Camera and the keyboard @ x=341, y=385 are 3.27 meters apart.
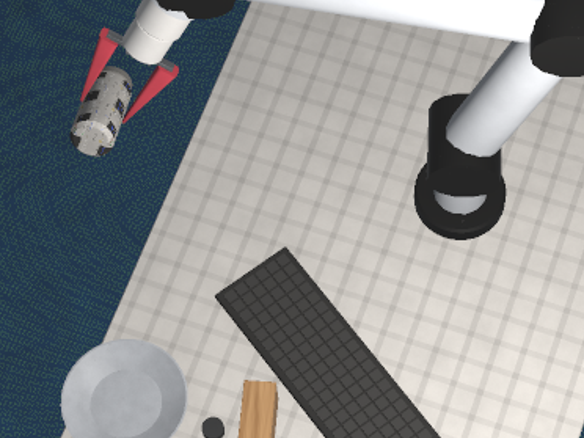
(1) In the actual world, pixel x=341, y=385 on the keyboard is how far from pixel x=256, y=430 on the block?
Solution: 0.19 meters
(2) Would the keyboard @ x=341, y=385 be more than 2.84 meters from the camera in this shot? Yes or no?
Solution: yes
